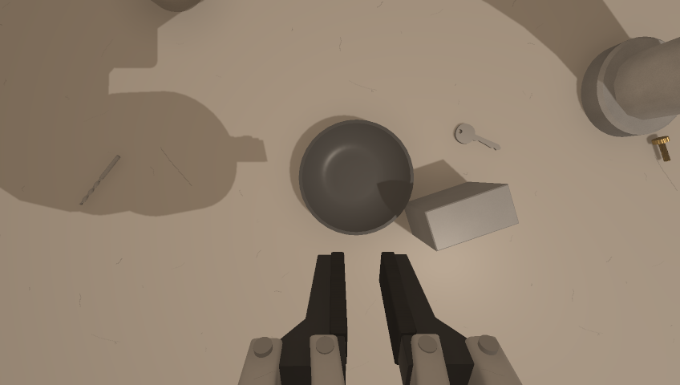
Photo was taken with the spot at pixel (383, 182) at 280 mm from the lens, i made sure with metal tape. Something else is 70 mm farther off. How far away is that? 350 mm
